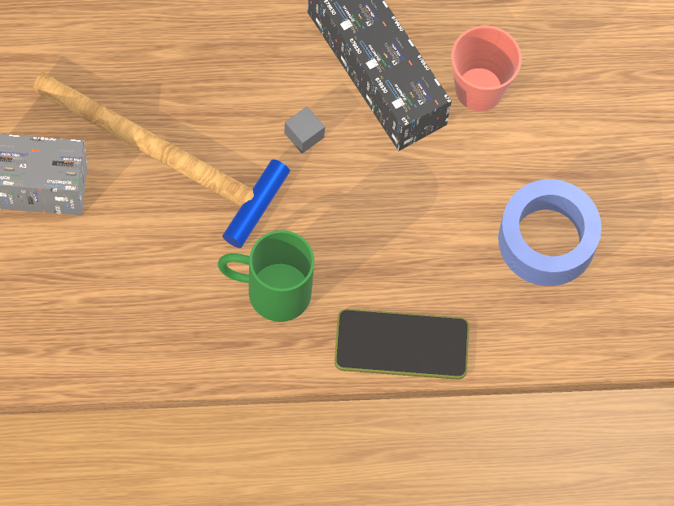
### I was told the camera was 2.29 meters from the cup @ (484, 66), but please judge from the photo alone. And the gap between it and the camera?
3.05 meters

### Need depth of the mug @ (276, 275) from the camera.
2.95 meters

